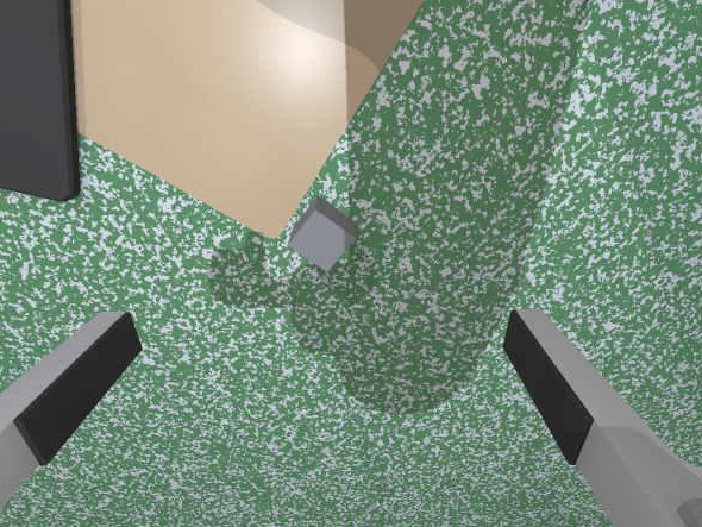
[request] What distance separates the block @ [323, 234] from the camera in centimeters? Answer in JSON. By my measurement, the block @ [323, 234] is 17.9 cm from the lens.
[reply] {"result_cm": 17.9}
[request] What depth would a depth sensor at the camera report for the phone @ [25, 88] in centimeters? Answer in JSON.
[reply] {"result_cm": 16.5}
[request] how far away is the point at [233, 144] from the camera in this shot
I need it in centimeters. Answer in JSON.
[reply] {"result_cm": 18.6}
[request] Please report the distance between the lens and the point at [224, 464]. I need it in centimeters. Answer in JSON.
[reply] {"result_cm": 29.5}
